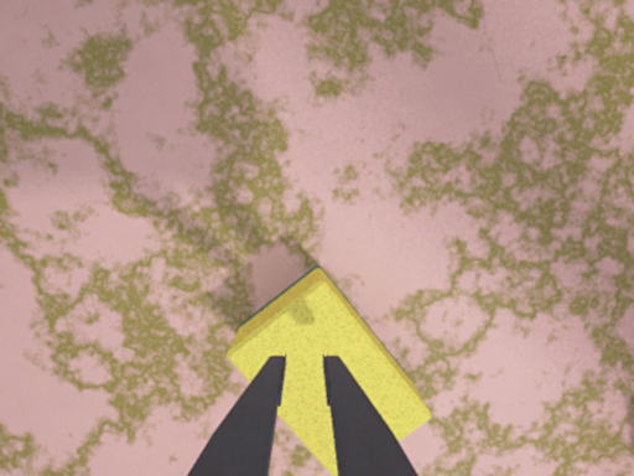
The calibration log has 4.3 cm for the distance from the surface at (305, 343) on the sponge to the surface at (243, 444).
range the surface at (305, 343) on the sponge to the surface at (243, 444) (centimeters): 4.3
